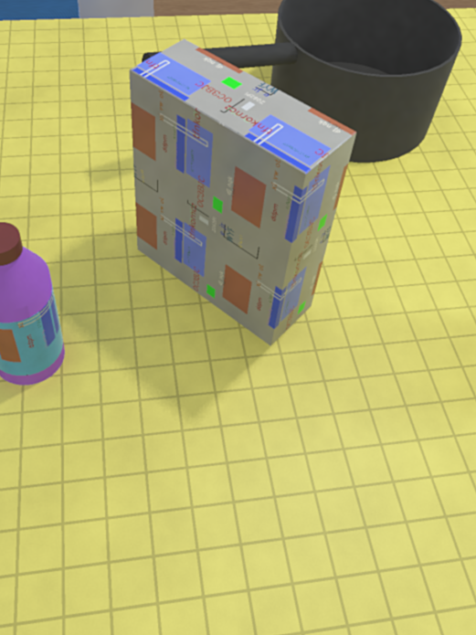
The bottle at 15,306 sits 50 centimetres from the camera.
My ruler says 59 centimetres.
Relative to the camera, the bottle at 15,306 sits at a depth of 59 centimetres.
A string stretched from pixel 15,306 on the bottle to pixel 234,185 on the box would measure 21 centimetres.
